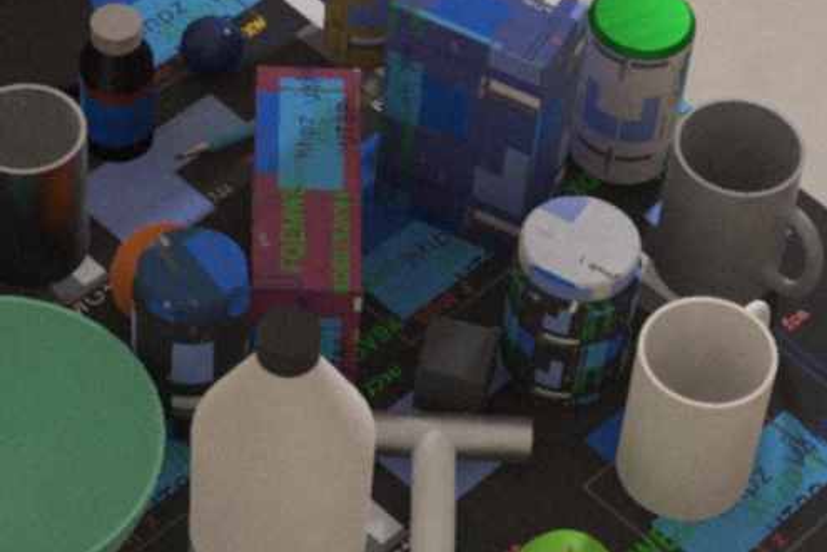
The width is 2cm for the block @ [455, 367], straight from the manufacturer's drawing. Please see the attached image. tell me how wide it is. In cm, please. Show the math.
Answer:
Actual size ≈ 2.0 cm (from the question)
So the width is 2.0 cm.
